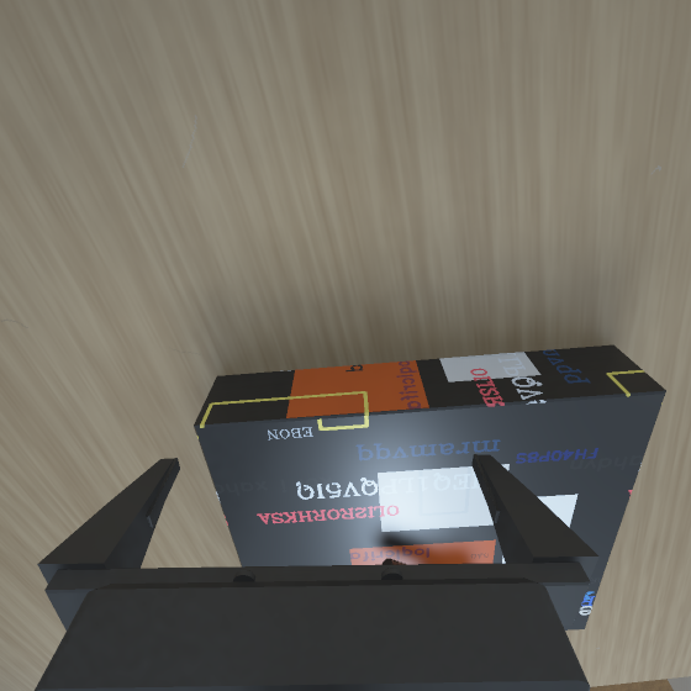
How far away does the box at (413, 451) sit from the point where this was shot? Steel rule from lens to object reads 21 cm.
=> The distance between the lens and the box at (413, 451) is 21 cm.
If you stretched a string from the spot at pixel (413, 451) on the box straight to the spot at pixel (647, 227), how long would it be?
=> The Euclidean distance from the spot at pixel (413, 451) on the box to the spot at pixel (647, 227) measures 15.5 cm.
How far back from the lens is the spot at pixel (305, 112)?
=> Measured from the camera, the spot at pixel (305, 112) is 17.8 cm away.
